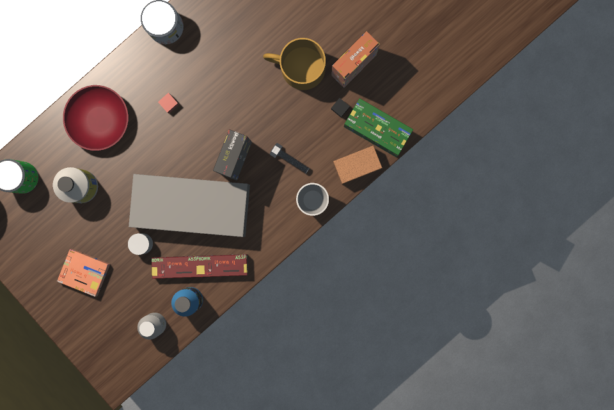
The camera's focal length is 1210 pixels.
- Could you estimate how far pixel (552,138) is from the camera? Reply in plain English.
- The z-distance from the camera to pixel (552,138) is 3.33 meters.
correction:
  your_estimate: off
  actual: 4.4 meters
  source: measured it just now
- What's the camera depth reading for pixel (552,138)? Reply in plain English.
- Measured from the camera, pixel (552,138) is 4.4 meters away.
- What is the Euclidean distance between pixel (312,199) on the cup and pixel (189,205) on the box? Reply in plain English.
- The vector from pixel (312,199) on the cup to pixel (189,205) on the box has a length of 0.34 meters.
